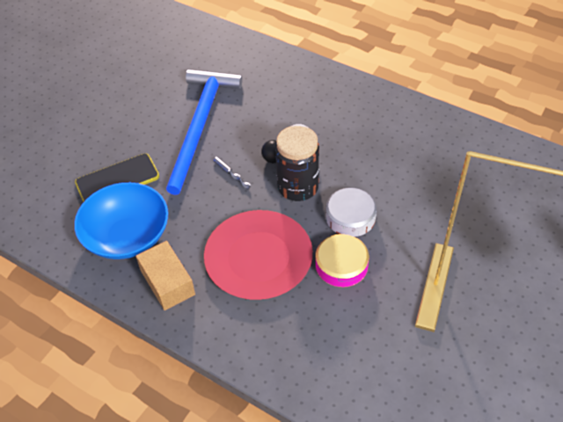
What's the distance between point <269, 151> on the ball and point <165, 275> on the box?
0.311 m
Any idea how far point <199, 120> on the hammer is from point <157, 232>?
About 0.261 m.
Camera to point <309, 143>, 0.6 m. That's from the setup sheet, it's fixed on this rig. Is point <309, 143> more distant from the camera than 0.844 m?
no
